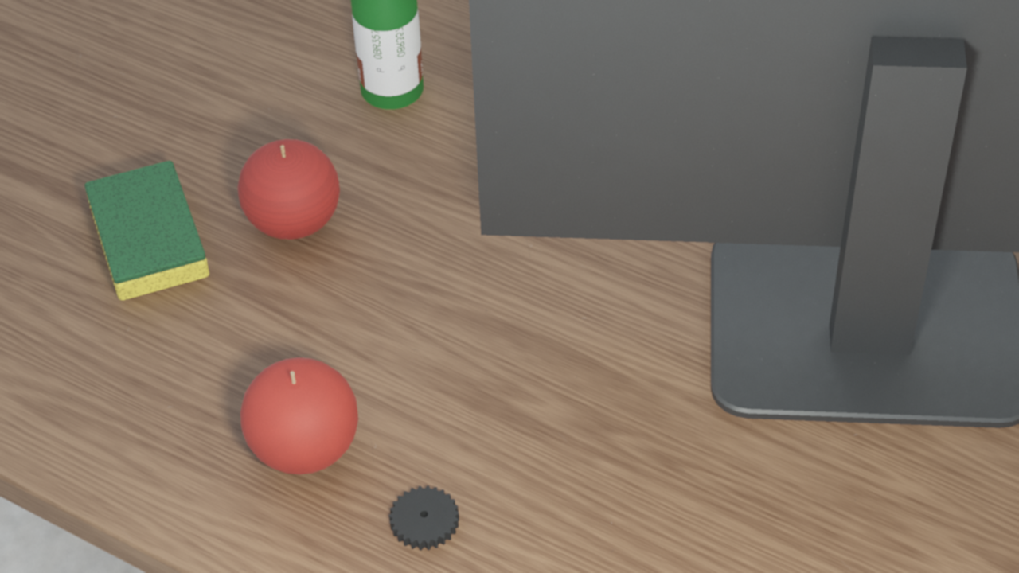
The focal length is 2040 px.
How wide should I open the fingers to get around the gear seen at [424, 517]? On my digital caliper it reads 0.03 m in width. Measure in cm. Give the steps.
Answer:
True size = 3.0 cm (given)
Answer: 3.0 cm
